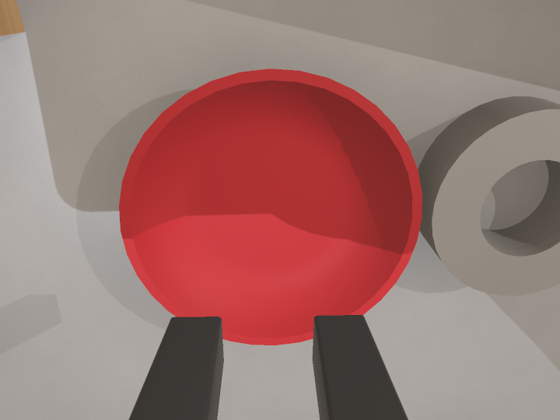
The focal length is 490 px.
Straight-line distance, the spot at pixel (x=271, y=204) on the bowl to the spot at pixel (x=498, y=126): 7.1 centimeters.
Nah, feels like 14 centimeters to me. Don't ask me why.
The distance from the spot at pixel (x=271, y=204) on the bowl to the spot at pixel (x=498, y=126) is 7.1 centimeters.
